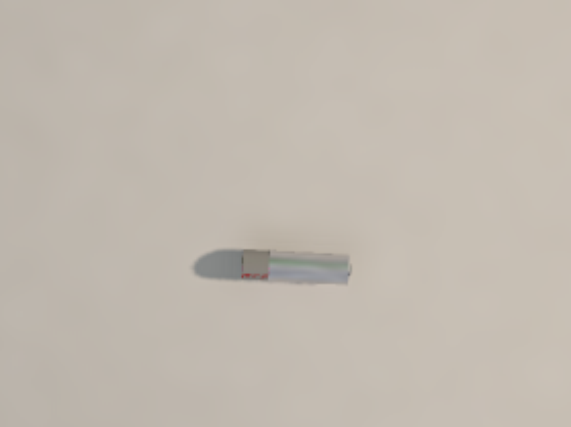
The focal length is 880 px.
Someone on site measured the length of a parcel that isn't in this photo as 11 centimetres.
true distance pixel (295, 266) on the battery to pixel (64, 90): 13 centimetres
